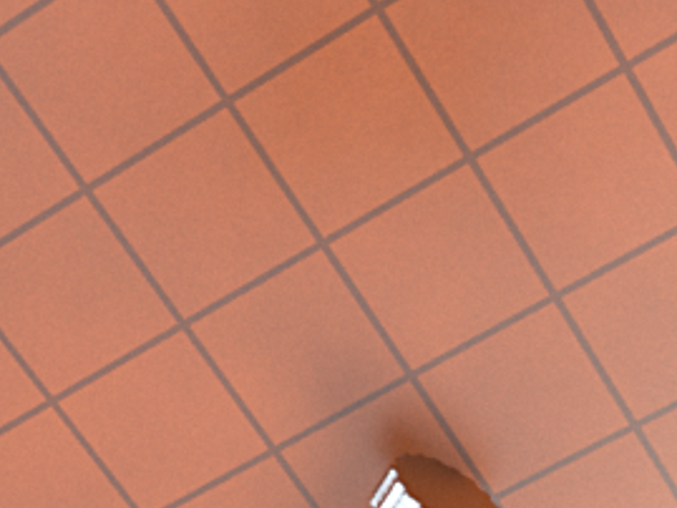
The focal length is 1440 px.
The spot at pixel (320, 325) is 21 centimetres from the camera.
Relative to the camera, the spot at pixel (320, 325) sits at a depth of 21 centimetres.
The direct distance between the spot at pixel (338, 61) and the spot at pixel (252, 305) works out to 3.8 centimetres.
